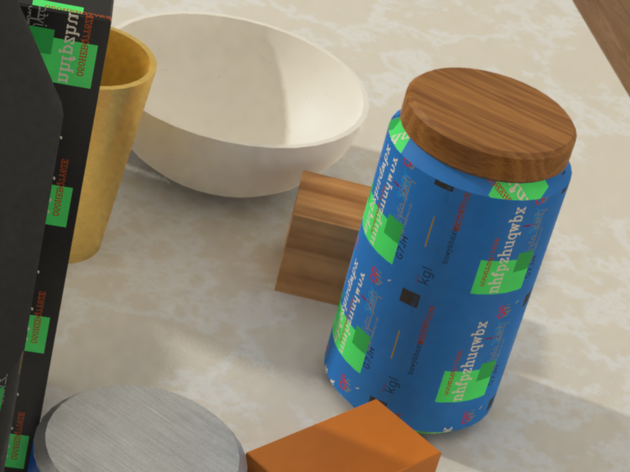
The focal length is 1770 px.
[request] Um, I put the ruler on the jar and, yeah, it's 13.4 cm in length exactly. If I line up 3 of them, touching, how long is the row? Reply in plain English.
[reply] That would be 40.2 cm.
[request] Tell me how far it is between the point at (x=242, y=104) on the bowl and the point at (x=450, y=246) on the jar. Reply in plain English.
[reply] Taking depth into account, the point at (x=242, y=104) on the bowl and the point at (x=450, y=246) on the jar are 24.5 cm apart.
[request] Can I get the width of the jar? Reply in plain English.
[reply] The physical width of the jar comes out to 6.8 cm.
